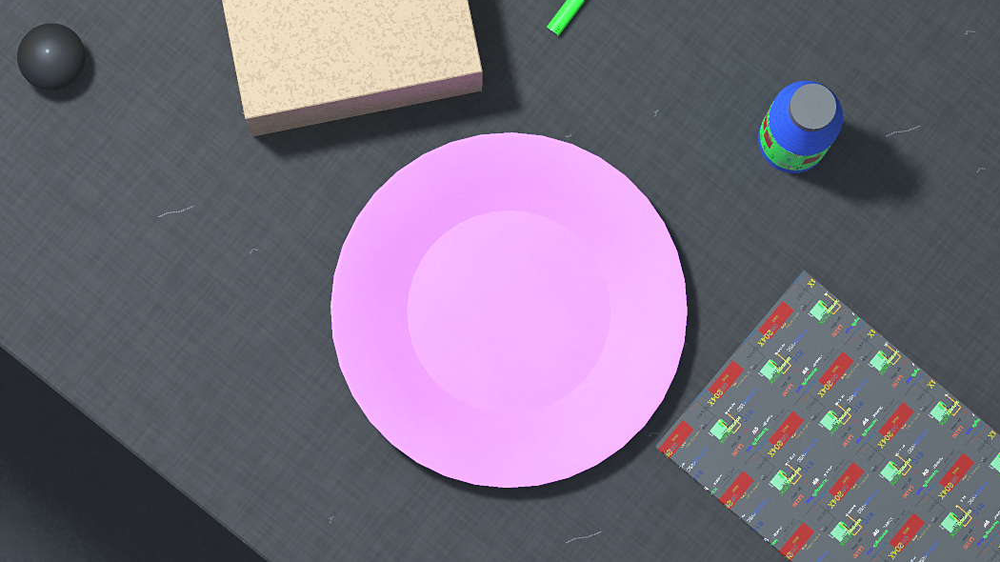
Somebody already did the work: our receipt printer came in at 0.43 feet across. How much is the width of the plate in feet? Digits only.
0.8
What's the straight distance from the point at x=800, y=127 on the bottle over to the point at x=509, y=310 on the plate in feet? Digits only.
0.8
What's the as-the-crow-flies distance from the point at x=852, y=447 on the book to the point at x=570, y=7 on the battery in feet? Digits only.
1.2
